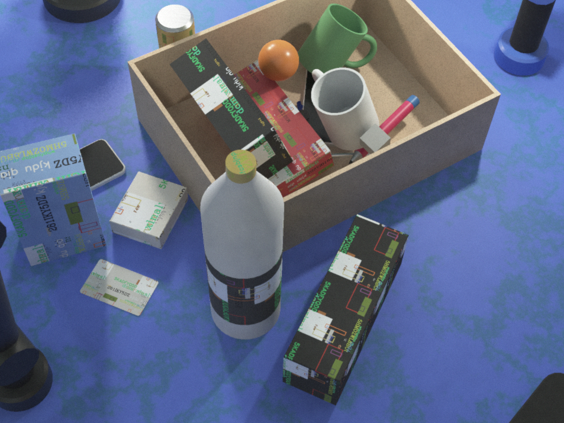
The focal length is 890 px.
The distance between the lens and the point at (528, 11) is 128 centimeters.
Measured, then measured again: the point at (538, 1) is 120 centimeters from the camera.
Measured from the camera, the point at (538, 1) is 120 centimeters away.
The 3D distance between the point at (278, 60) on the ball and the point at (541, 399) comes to 54 centimeters.
